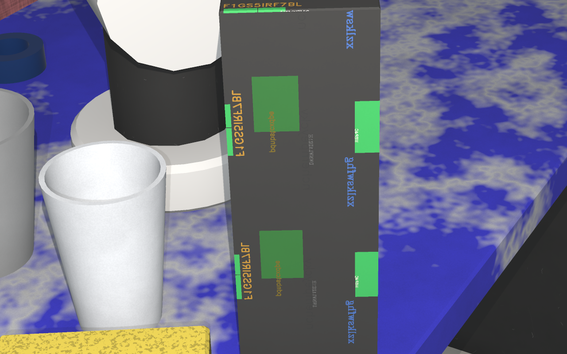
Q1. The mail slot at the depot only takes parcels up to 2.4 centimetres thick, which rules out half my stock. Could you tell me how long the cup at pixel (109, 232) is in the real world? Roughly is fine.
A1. The overall length of the cup at pixel (109, 232) works out to 10 centimetres.

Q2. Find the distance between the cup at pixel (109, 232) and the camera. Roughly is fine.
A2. The cup at pixel (109, 232) is at a depth of 63 centimetres.

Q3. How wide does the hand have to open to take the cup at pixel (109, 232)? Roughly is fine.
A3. The cup at pixel (109, 232) has a width of 6 centimetres.

